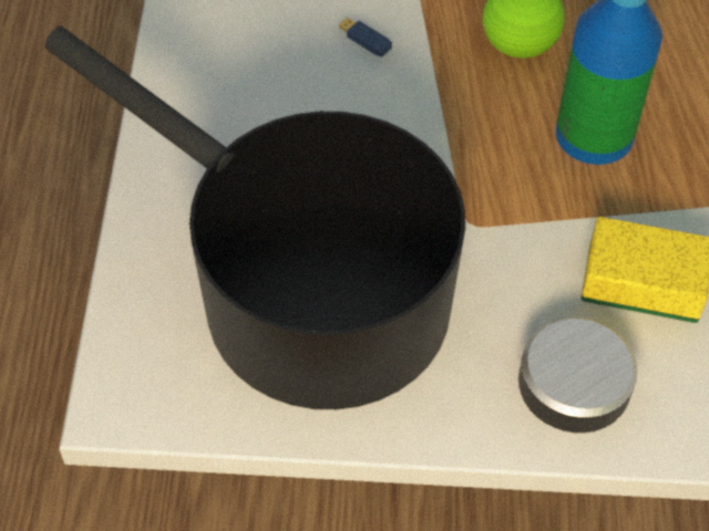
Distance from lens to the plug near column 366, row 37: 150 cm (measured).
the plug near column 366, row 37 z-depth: 150 cm
